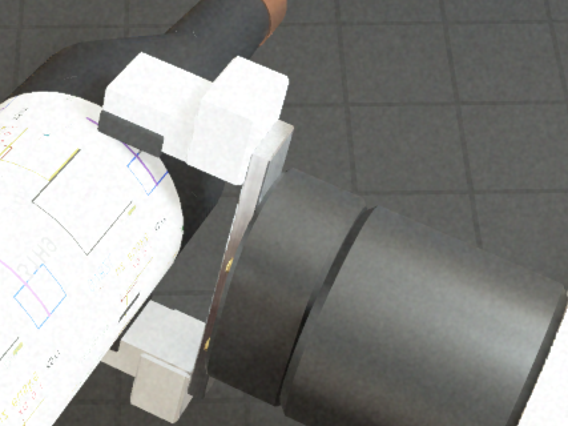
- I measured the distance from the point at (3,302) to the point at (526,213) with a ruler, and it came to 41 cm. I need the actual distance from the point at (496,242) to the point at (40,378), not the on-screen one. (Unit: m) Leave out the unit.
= 0.379
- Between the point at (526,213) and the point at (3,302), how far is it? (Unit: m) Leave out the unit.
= 0.41
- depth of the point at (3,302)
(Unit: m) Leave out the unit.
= 0.441
